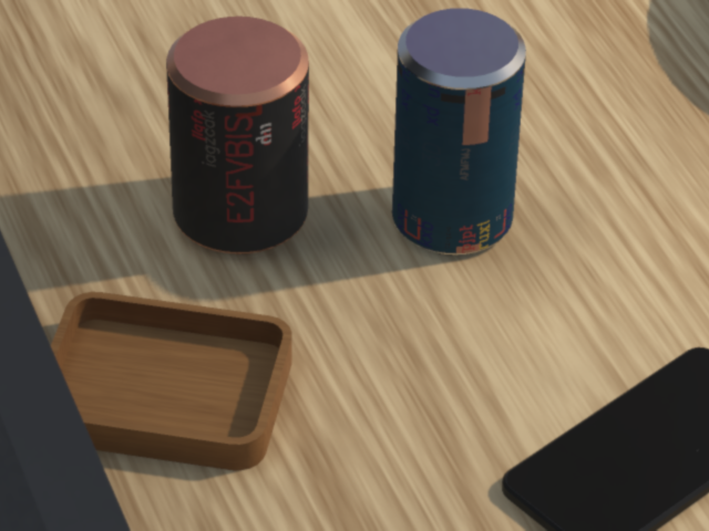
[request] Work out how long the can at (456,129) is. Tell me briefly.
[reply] Looks like 0.13 meters.
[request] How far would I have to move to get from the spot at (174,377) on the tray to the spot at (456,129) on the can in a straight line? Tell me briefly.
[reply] Roughly 0.19 meters.
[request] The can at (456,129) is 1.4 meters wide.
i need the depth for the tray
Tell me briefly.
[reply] About 1.3 meters from the camera.
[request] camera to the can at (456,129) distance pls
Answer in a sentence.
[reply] It's about 1.31 meters away.
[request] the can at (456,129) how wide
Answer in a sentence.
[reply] Roughly 0.07 meters. The 1.4 meters figure must have the wrong number or unit.
